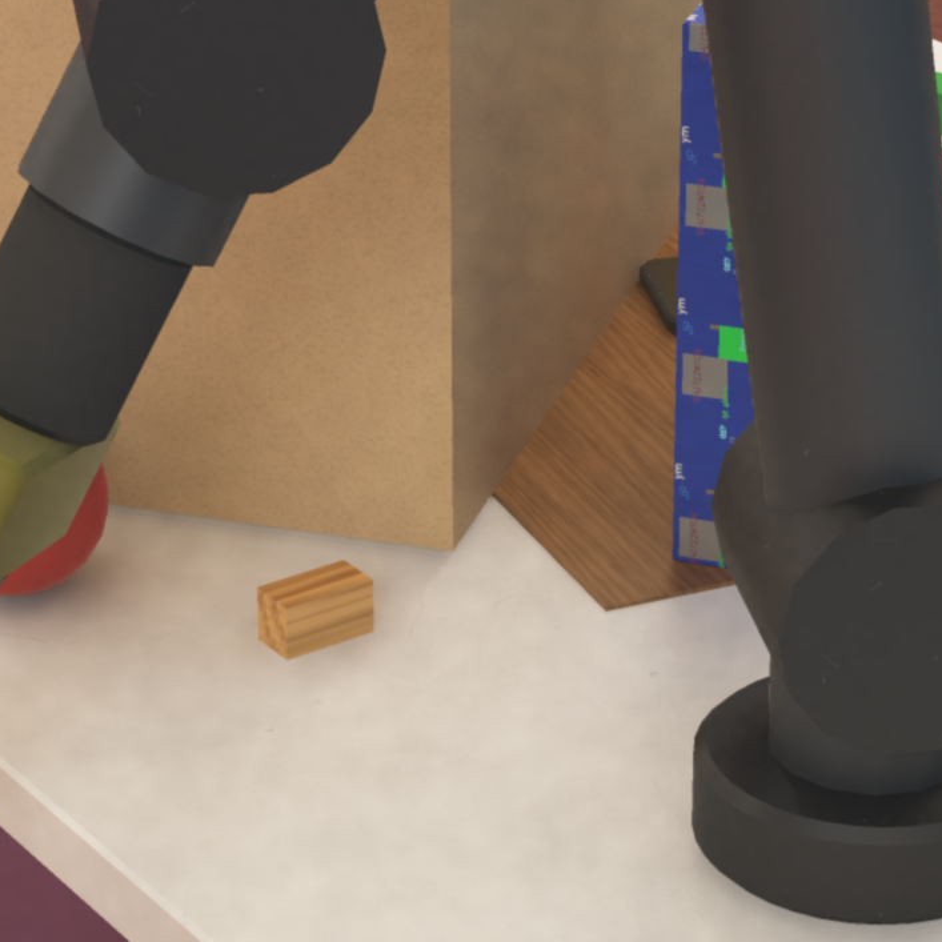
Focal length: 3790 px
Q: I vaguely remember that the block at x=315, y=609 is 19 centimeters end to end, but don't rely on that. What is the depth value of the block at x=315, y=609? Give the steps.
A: Real size: about 4.2 cm
Edge pixels: (259, 628), (372, 590)
Size in the image = sqrt((372 - 259)^2 + (628 - 590)^2) = 119 px
Distance from the camera = focal length * real size / size in the image = 3790 * 4.2 / 119 = 133.8 cm
